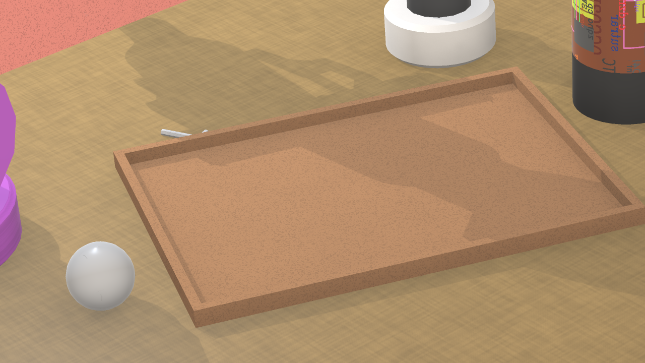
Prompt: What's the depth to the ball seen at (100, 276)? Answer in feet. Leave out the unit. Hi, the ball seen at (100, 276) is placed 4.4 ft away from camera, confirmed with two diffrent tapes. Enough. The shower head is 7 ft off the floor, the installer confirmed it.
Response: 4.4

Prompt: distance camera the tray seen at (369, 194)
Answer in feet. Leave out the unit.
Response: 4.8

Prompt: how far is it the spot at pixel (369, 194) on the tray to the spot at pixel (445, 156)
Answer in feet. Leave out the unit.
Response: 0.2

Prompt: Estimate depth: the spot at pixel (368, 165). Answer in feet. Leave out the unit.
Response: 4.9

